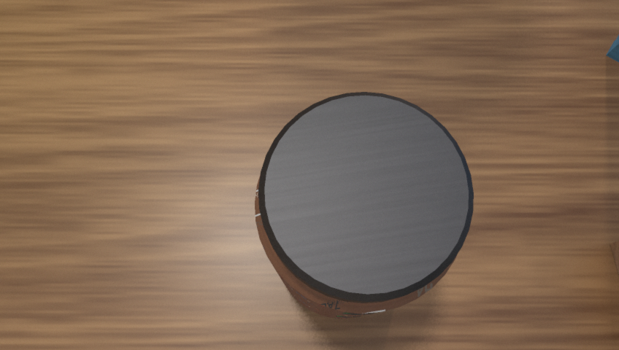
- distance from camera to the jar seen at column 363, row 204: 0.166 meters.
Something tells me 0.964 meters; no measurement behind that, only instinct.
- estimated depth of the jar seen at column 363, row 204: 0.166 meters.
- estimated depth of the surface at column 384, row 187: 0.168 meters.
